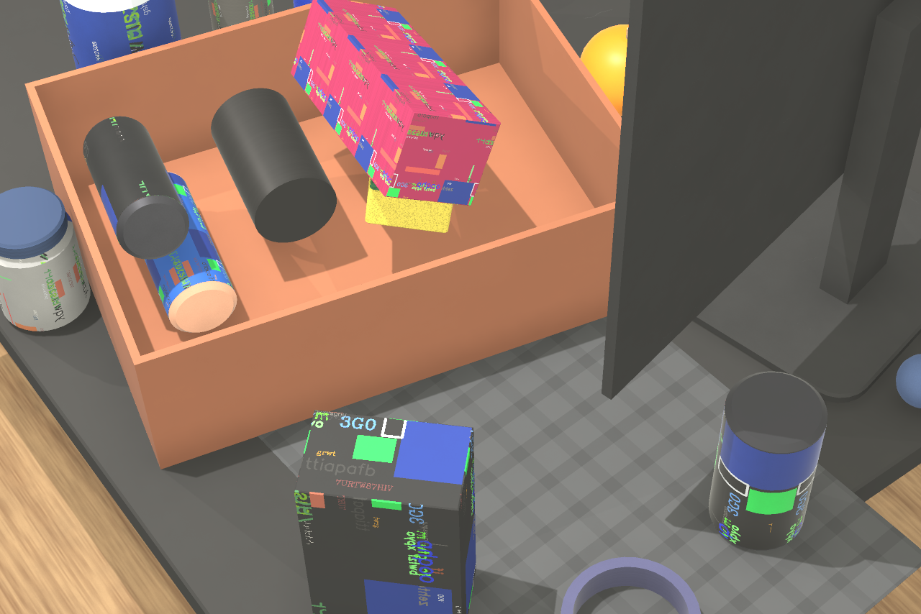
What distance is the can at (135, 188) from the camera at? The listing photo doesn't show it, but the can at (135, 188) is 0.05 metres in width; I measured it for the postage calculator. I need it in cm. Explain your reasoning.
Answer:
Real size = 5.0 cm (given)
Edge pixels: (102, 202), (167, 173)
Apparent size = √((167 - 102)² + (202 - 173)²) = 71 px
Focal length ≈ 1760 px
Distance = focal length · real size / apparent size = 1760 · 5.0 / 71 = 123.9 cm
